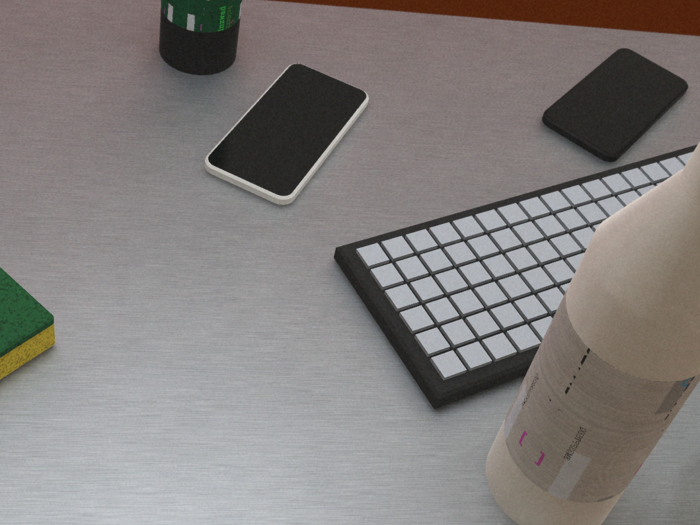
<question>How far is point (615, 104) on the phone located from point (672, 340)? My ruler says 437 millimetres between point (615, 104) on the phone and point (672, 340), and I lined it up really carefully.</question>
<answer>437 millimetres</answer>
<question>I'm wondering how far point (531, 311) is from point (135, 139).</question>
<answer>302 millimetres</answer>
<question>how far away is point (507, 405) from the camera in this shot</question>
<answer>662 millimetres</answer>
